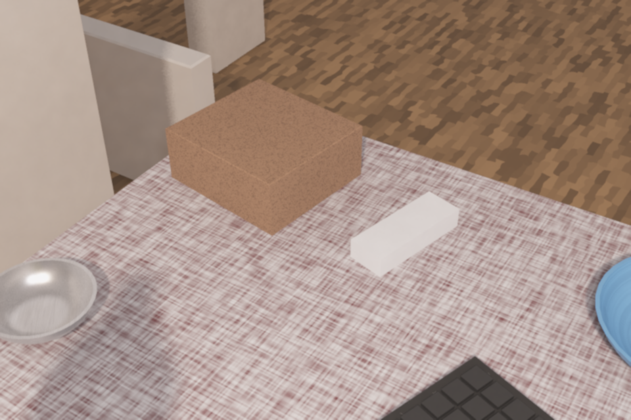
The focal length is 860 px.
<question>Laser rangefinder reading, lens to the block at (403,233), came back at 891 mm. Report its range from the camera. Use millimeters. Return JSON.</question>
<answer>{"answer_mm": 891}</answer>
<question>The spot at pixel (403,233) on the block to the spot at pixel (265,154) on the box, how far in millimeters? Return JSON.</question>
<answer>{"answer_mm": 172}</answer>
